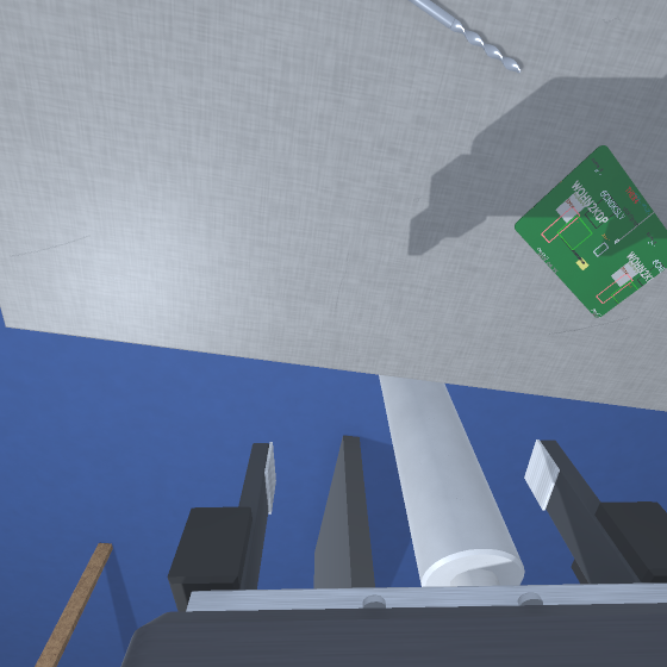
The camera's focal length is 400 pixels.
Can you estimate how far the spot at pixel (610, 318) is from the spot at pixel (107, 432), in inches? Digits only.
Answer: 58.1
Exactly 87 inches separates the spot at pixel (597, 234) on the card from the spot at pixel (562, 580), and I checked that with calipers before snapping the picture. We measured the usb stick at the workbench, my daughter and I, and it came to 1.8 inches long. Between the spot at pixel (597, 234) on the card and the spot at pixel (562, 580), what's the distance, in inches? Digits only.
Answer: 87
